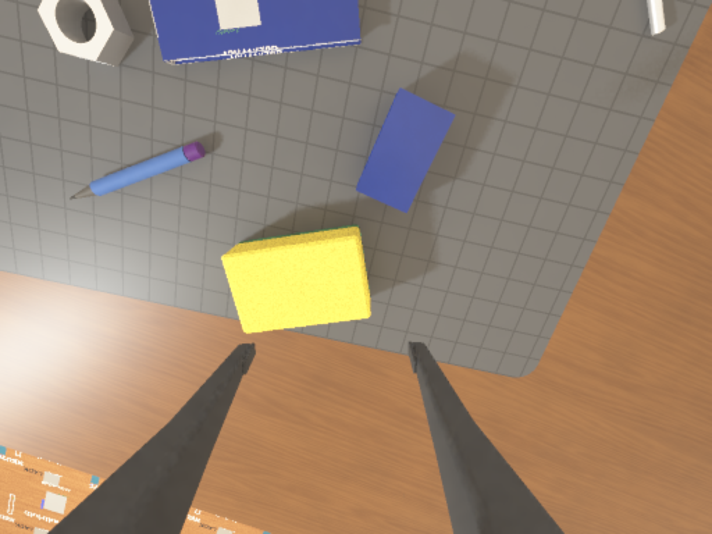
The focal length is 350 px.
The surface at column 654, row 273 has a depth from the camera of 27.3 cm.
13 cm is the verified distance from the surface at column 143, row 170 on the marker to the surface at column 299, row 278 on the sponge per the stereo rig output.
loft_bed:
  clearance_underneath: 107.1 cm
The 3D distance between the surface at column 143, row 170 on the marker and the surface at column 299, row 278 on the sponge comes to 13 cm.
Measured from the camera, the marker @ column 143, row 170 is 24 cm away.
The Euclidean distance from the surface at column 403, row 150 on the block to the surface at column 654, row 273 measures 21.7 cm.
